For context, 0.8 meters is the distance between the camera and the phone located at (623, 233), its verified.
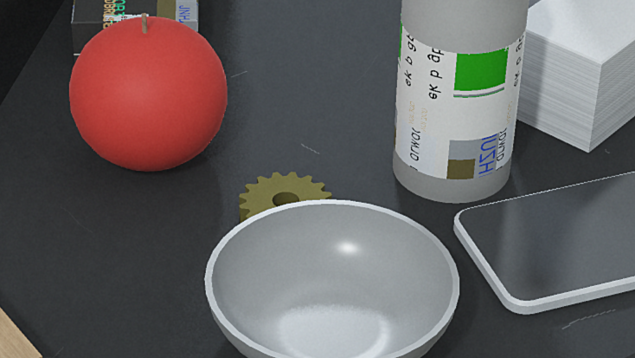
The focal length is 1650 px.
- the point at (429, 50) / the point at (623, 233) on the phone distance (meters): 0.13
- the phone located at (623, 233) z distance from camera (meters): 0.8
